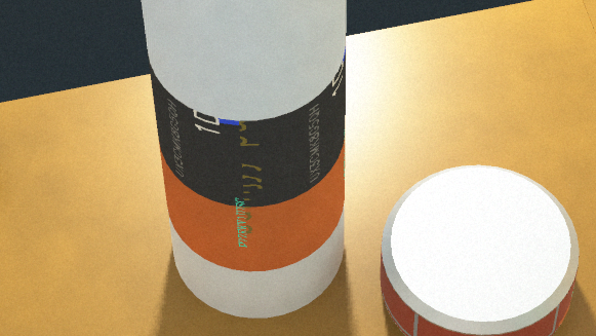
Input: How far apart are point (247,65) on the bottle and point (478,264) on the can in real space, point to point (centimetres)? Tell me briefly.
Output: Approximately 17.6 cm.
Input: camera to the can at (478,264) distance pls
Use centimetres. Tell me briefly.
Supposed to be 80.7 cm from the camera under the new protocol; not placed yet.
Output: Maybe 85 cm.
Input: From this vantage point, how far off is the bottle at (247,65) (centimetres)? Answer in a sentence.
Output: It's 72.3 cm away.
